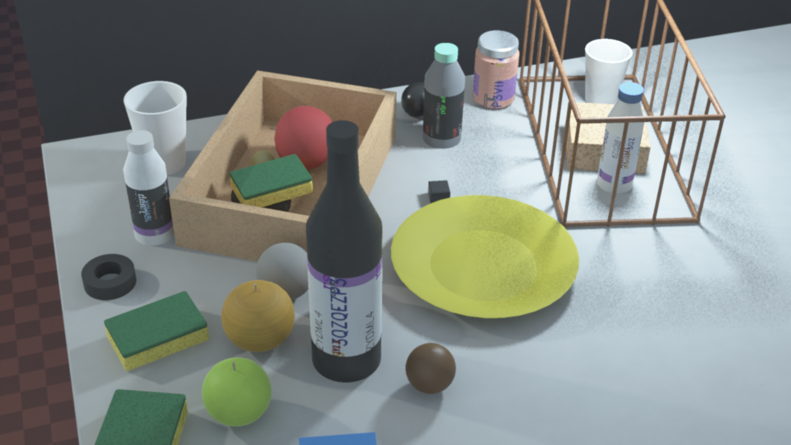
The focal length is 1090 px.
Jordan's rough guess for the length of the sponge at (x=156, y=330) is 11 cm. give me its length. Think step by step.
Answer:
Depth ~ 118.8 cm
Edges: (112, 347), (200, 312)
Size in the image = sqrt((200 - 112)**2 + (347 - 312)**2) = 95 px
Actual size = depth * size in the image / focal length = 118.8 * 95 / 1090 = 10.4 cm
